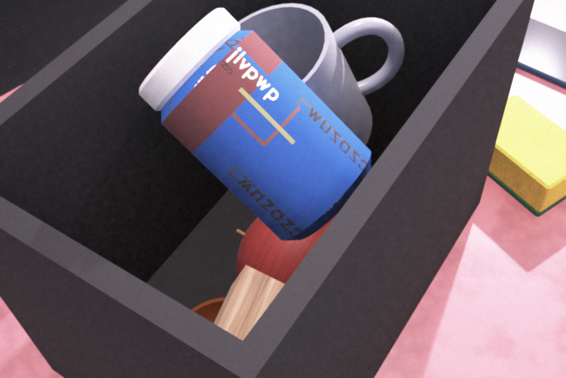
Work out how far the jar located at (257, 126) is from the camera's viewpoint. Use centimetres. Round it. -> 33
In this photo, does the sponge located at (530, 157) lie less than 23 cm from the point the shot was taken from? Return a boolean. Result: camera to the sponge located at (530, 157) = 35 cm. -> False
